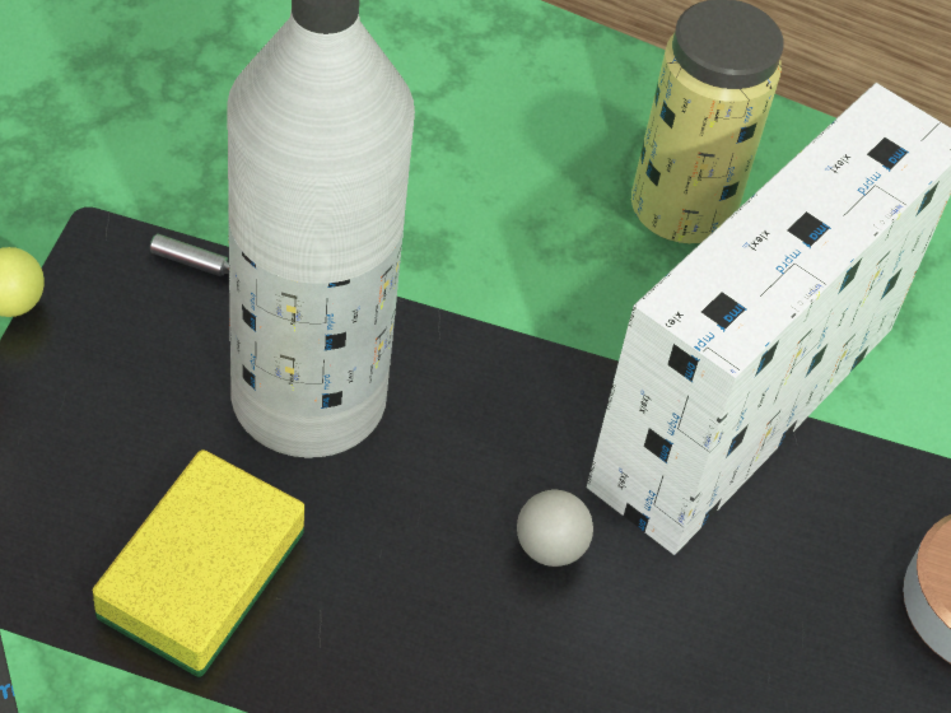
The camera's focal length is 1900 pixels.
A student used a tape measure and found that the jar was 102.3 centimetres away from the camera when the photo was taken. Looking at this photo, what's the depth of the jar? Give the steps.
Distance from the camera = 102.3 cm (from the question)
Answer: 102.3 cm
